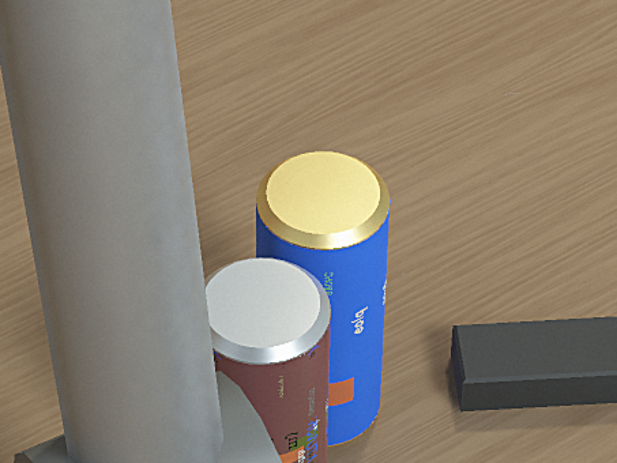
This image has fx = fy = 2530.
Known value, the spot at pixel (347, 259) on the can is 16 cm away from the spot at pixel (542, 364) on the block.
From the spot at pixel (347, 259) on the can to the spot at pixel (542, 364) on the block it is 16 cm.
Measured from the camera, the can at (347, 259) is 118 cm away.
